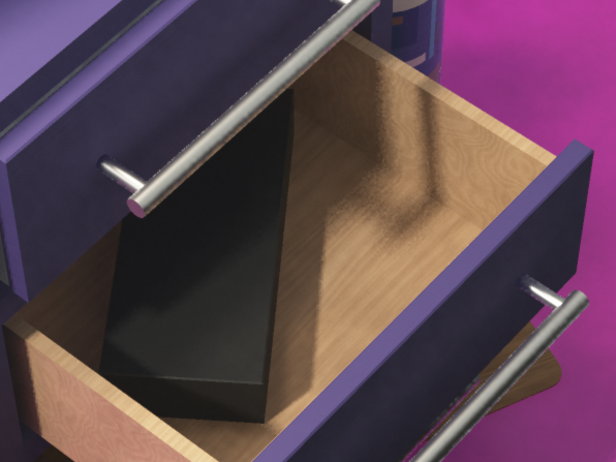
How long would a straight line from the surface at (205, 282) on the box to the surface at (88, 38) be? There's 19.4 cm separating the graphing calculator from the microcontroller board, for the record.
approx 20.9 cm

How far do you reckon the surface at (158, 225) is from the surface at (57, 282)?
About 6.7 cm.

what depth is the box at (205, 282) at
Depth: 122.9 cm.

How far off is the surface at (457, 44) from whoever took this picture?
That's 157.4 cm.

